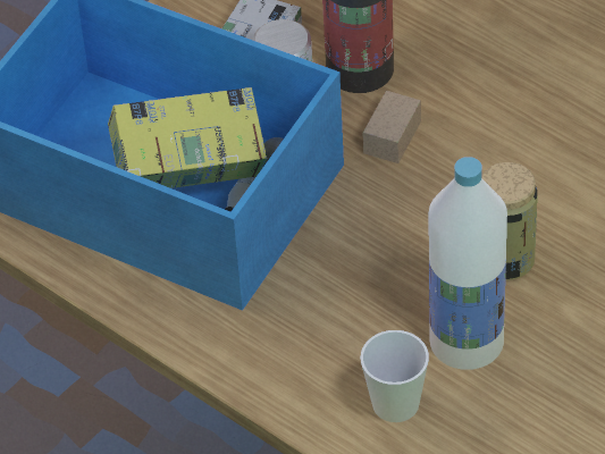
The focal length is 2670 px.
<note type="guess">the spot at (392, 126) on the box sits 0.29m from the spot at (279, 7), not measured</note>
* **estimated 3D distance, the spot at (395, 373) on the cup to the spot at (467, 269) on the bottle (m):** 0.19
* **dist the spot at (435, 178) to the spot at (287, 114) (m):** 0.2
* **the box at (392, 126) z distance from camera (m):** 3.33
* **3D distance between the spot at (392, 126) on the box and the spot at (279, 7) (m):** 0.27
